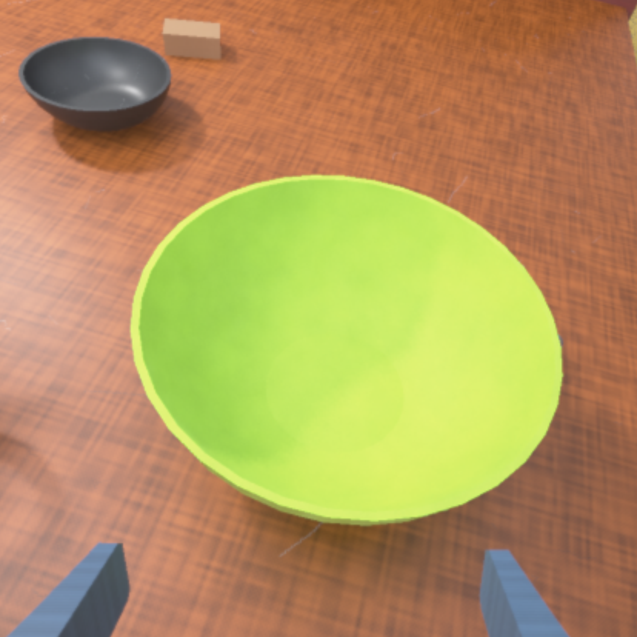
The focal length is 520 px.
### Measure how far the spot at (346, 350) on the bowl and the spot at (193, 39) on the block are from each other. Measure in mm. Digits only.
348

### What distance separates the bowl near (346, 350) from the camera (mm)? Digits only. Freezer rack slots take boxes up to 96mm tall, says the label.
304

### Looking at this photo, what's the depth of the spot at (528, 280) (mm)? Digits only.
258

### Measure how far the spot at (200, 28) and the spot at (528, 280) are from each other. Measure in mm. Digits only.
401

